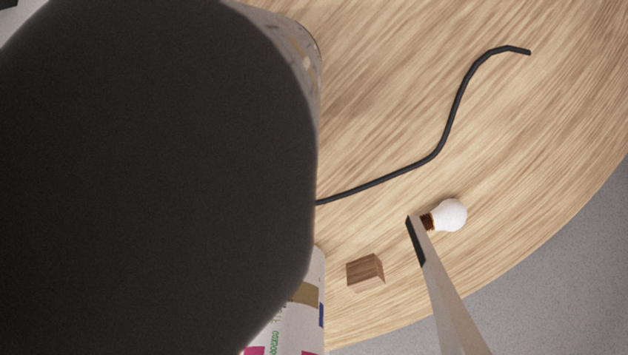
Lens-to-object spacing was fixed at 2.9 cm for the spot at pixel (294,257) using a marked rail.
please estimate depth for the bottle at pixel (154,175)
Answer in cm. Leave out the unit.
1.4

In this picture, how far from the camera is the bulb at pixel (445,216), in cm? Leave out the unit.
20.3

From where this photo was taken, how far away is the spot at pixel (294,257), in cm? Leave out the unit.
2.9

